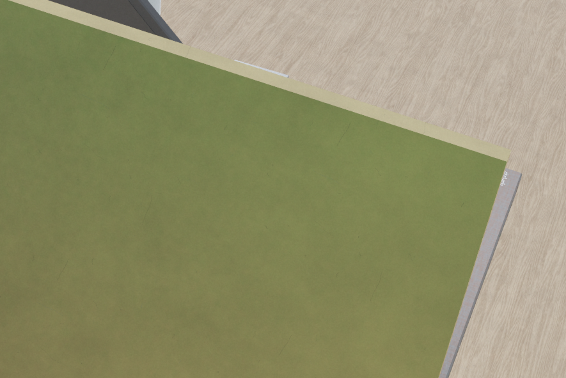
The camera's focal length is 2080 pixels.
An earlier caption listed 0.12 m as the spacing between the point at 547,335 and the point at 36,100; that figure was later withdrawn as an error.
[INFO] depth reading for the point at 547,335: 3.94 m
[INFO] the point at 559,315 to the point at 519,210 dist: 0.43 m
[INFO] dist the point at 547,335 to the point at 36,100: 2.69 m
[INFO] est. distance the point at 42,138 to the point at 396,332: 0.26 m
